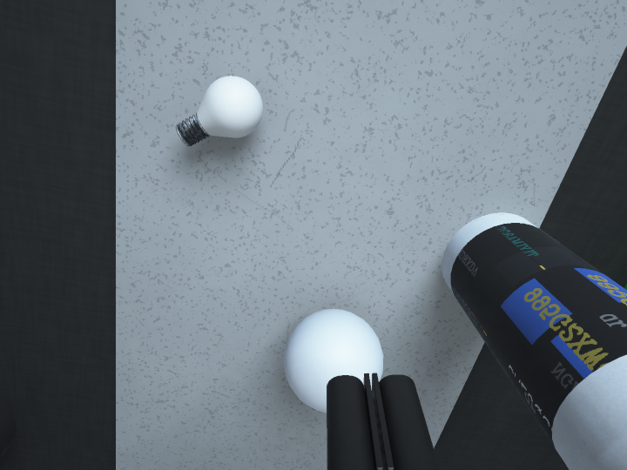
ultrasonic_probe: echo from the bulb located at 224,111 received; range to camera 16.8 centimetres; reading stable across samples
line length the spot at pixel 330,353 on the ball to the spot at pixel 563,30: 19.2 centimetres
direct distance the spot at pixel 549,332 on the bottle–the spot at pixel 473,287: 5.2 centimetres
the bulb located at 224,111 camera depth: 16.8 centimetres
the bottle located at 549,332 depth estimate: 14.3 centimetres
